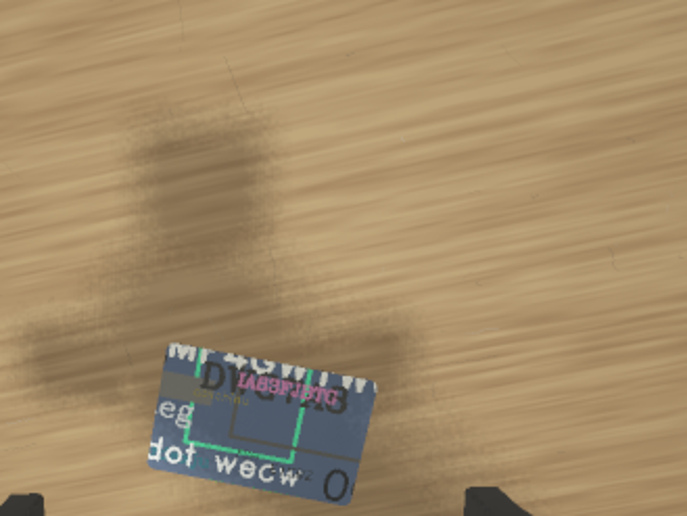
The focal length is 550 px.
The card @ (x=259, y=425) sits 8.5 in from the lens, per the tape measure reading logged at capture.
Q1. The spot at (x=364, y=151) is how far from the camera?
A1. 8.8 in

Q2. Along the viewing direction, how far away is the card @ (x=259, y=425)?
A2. 8.5 in

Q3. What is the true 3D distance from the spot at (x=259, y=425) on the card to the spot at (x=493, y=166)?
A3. 5.3 in

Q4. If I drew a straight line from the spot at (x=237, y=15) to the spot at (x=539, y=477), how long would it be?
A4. 8.5 in

